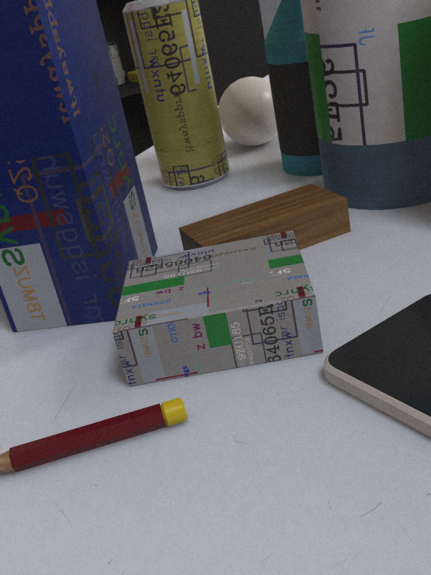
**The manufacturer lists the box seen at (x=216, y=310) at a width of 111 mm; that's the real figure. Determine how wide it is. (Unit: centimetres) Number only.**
11.1

